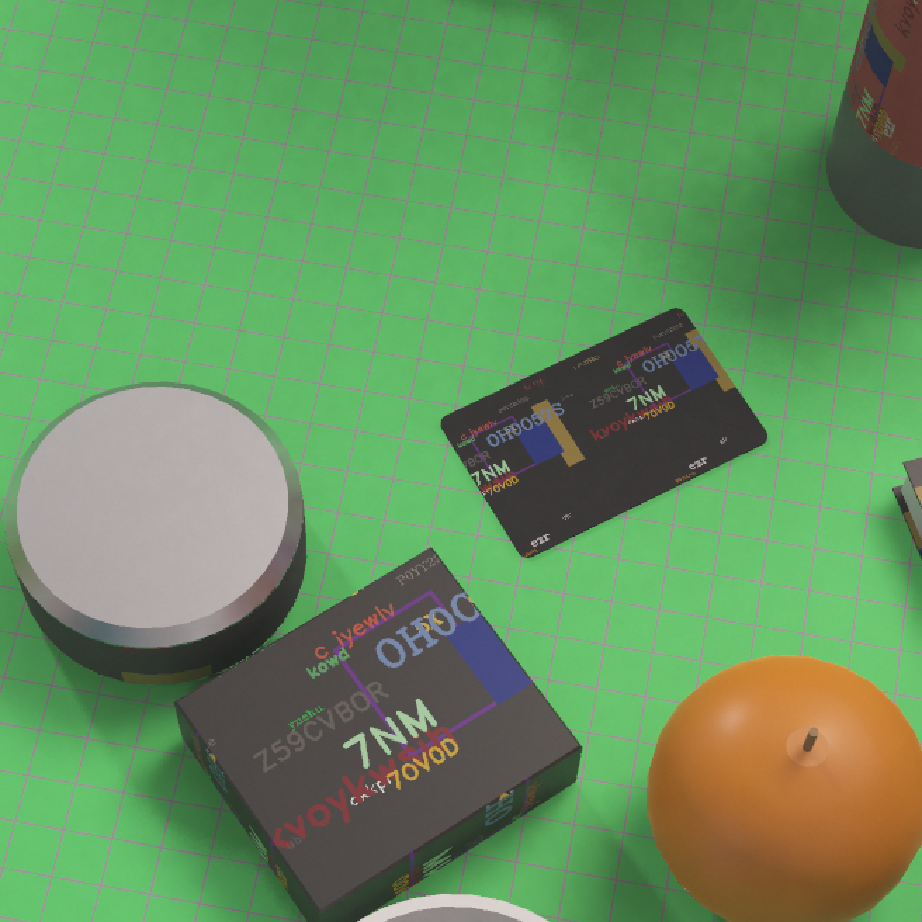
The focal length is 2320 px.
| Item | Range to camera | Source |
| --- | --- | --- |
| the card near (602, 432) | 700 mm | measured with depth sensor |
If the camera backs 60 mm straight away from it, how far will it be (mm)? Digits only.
760
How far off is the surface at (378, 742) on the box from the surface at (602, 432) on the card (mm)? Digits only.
133
